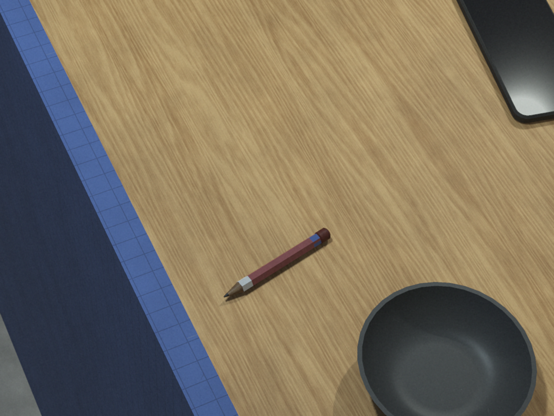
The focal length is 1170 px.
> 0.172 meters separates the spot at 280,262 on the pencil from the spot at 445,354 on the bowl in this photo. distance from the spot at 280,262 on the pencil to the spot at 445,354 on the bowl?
0.172 meters
